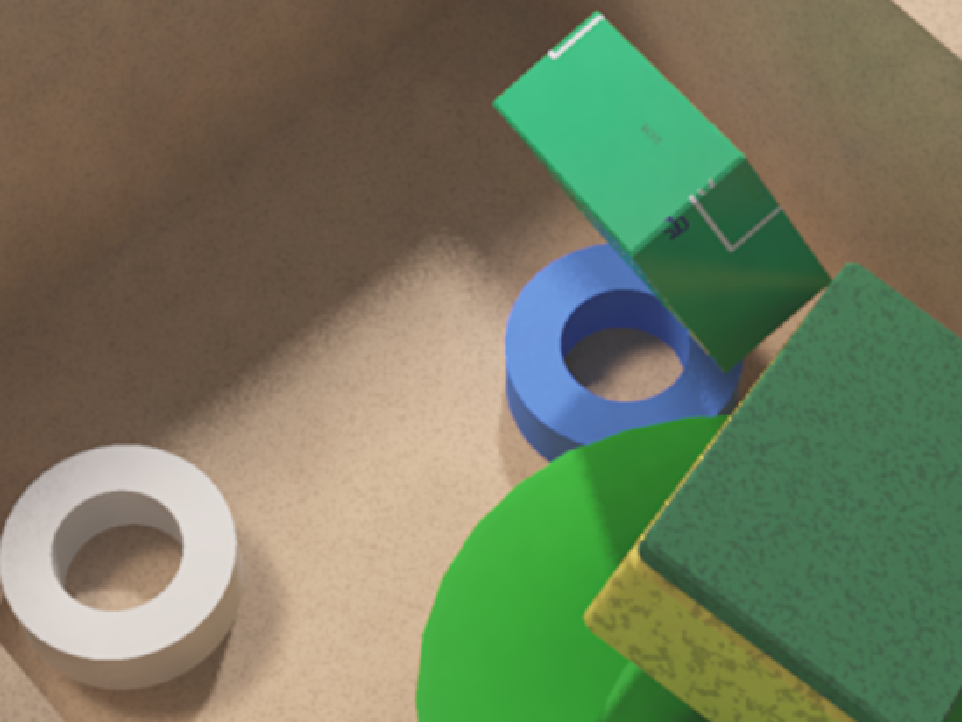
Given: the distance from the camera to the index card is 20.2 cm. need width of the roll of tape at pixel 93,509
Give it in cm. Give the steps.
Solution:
Distance: about 57.4 cm
Edges: (17, 620), (229, 514)
Span in pixels = sqrt((229 - 17)^2 + (620 - 514)^2) = 237 px
Focal length: about 2420 px
Actual span = distance * span in pixels / focal length = 57.4 * 237 / 2420 = 5.6 cm
